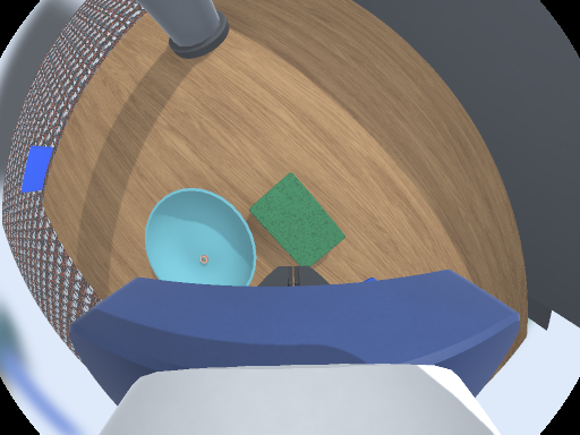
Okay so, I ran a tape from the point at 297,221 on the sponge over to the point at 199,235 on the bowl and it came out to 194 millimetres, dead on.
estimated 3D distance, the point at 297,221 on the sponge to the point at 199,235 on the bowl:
194 millimetres
